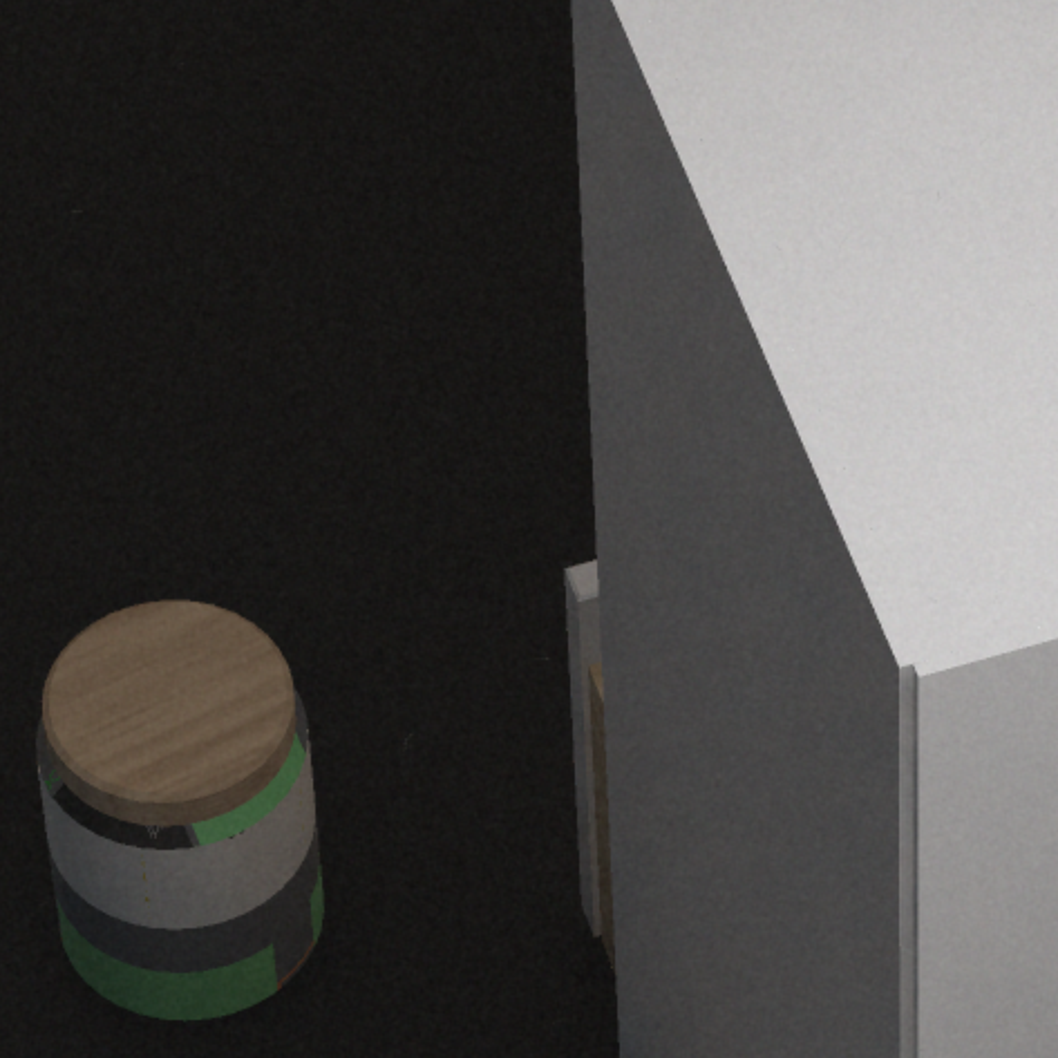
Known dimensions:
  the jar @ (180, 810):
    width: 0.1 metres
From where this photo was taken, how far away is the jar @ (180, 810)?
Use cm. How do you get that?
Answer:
Real size = 10.0 cm (from the question)
Endpoints: (44, 822), (314, 798)
Size in pixels = sqrt((314 - 44)**2 + (822 - 798)**2) = 271 px
Focal length ~ 8850 px
Depth = focal length * real size / size in pixels = 8850 * 10.0 / 271 = 326.6 cm
